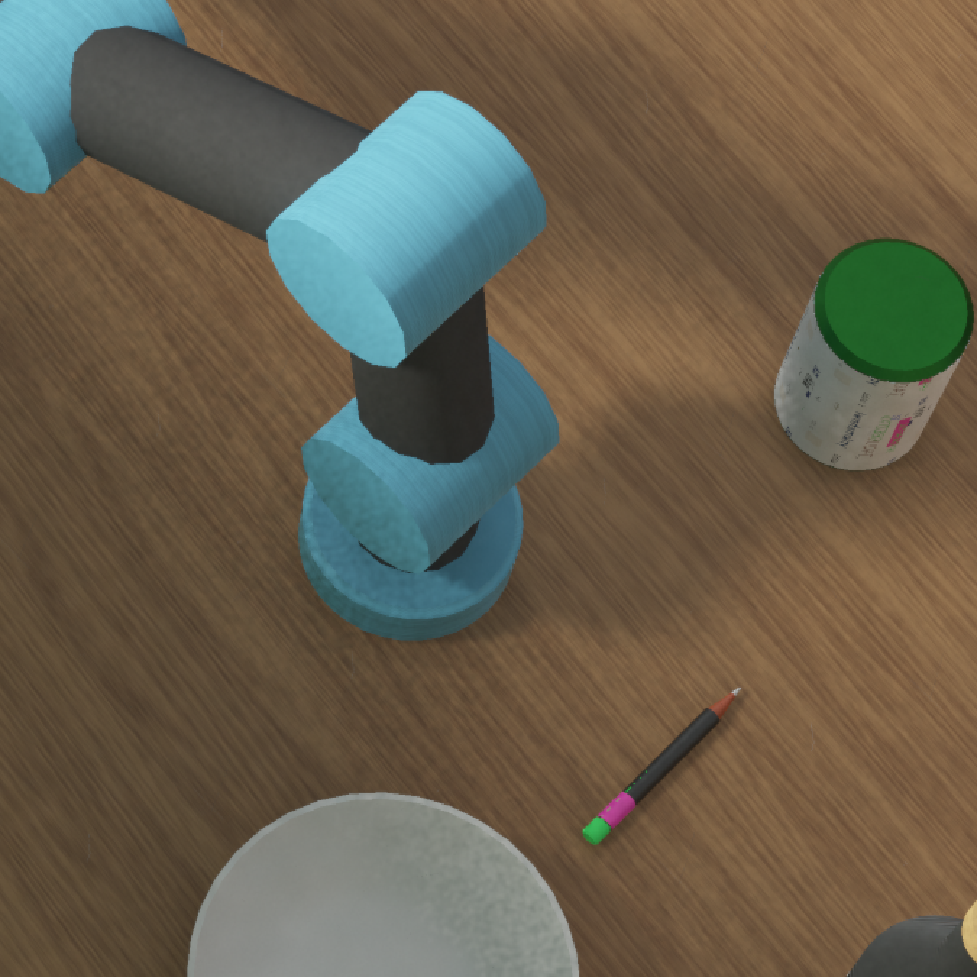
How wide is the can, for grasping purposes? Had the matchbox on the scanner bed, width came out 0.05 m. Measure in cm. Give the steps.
Depth ≈ 178.5 cm
Edges: (801, 319), (943, 390)
Span in pixels = √((943 − 801)² + (390 − 319)²) = 159 px
Focal length ≈ 3860 px
Physical span = depth × span in pixels ÷ focal length = 178.5 × 159 ÷ 3860 = 7.4 cm
